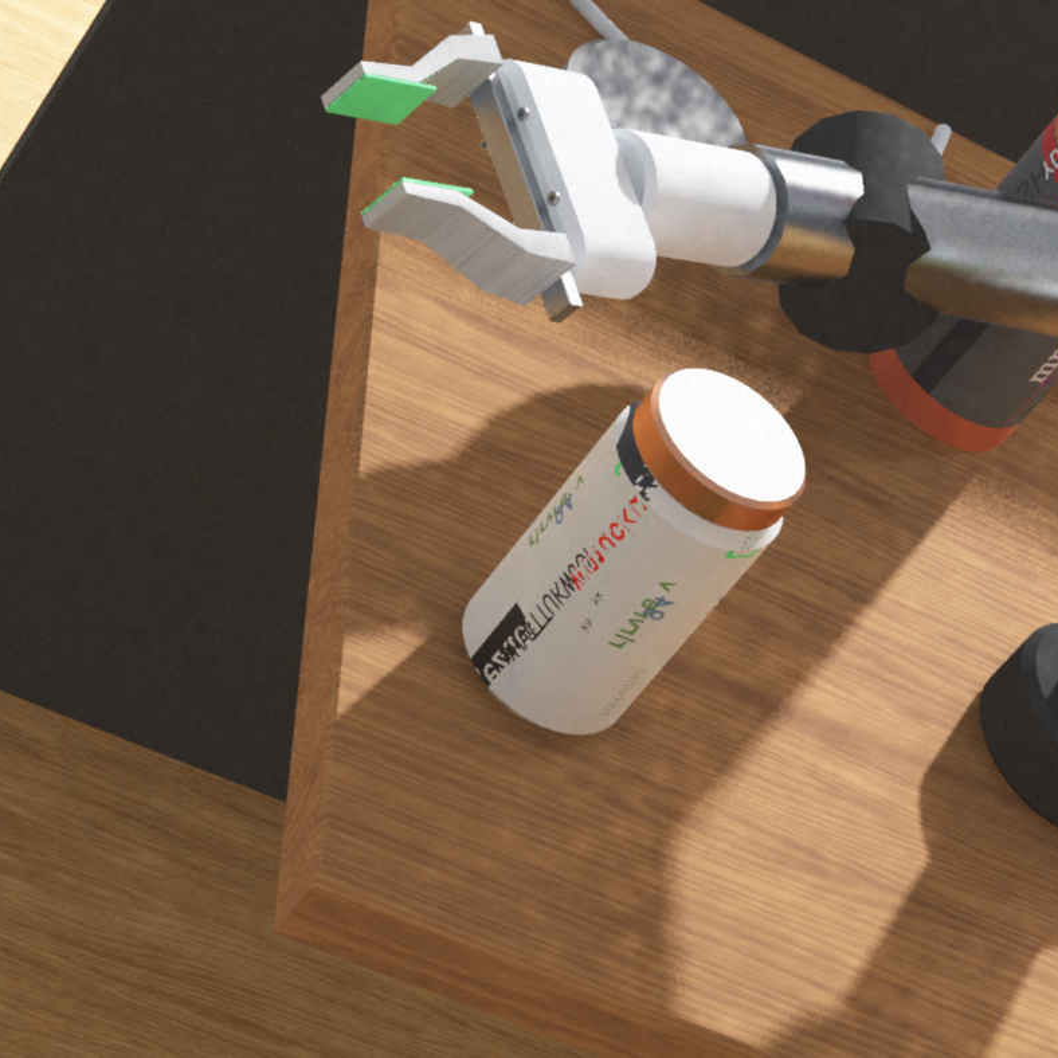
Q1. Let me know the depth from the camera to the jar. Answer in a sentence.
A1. It's roughly 119 cm from the lens.

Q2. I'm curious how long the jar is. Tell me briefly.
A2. Around 13 cm long.

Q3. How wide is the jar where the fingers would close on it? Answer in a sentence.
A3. My estimate is 6 cm.

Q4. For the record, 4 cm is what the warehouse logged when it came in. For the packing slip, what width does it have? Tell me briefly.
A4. 4 cm, as you mentioned.

